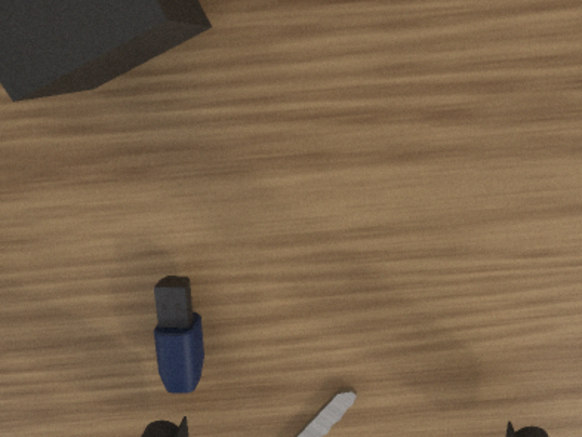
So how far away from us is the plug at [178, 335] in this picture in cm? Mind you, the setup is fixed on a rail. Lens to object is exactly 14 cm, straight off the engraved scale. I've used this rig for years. 14 cm
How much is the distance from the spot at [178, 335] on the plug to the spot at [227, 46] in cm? roughly 7.2 cm
